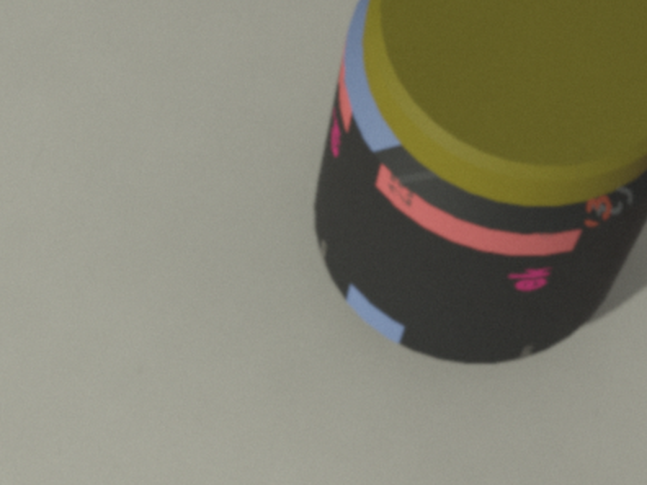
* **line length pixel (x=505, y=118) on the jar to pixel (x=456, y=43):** 1.7cm
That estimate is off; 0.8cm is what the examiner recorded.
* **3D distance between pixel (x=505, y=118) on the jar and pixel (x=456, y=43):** 0.8cm
